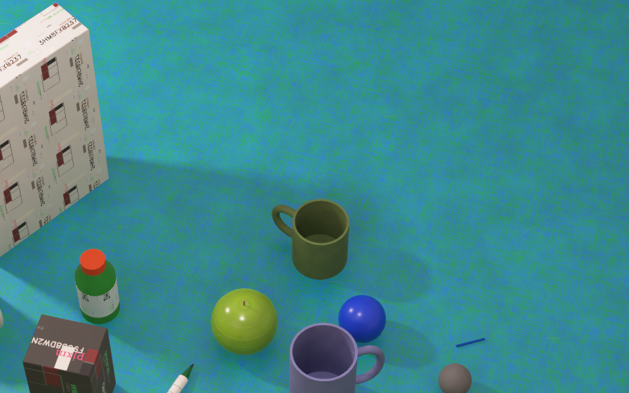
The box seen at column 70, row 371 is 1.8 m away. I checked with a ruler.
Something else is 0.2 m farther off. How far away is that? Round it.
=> 2 m
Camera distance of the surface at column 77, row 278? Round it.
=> about 1.9 m
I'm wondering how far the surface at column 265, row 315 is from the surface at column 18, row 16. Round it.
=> about 0.6 m
